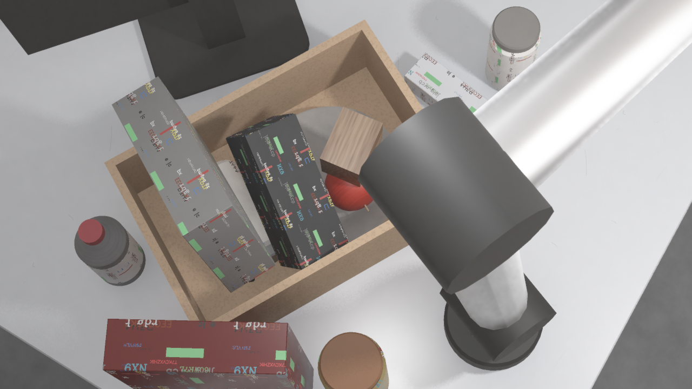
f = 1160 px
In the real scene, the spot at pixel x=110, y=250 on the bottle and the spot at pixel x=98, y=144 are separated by 9 in, point to point.
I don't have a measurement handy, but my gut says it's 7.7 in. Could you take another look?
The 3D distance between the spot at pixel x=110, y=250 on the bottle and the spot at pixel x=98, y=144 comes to 9 in.
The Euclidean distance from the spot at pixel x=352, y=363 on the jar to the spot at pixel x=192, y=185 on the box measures 10.9 in.
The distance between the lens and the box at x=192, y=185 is 50.5 in.
